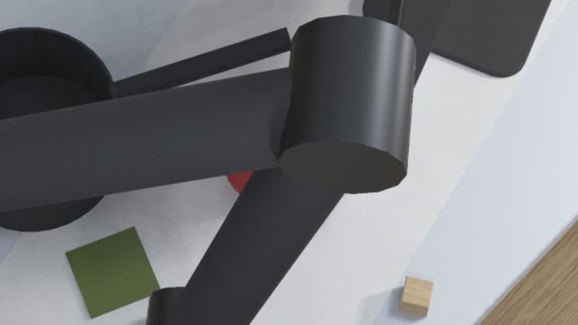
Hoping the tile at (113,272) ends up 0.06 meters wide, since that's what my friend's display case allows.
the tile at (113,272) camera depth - 1.74 meters
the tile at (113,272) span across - 0.07 meters
